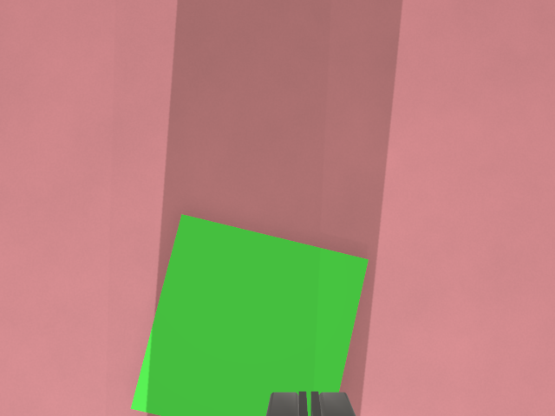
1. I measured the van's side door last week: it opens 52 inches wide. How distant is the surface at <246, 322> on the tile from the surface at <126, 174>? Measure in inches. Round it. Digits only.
3
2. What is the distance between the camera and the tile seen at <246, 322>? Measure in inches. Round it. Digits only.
8
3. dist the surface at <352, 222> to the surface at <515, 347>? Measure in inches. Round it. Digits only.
3
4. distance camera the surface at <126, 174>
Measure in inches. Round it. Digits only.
8
